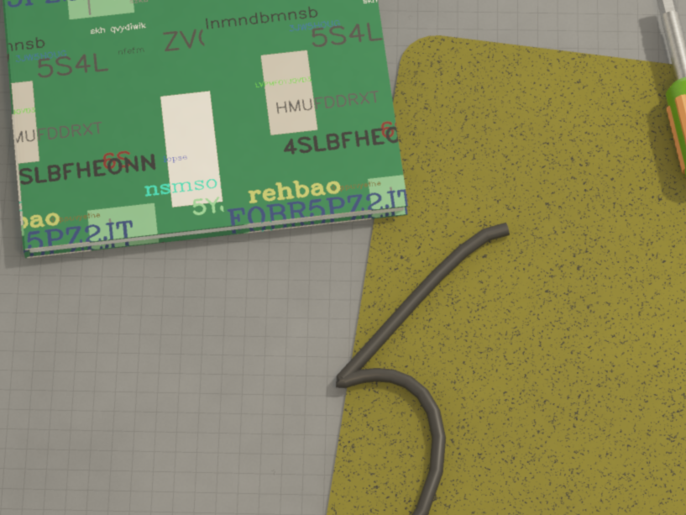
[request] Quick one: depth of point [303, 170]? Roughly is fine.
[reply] 1.3 m
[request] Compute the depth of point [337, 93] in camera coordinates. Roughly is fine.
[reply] 1.3 m
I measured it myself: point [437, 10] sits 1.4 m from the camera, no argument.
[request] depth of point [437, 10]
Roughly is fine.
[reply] 1.4 m
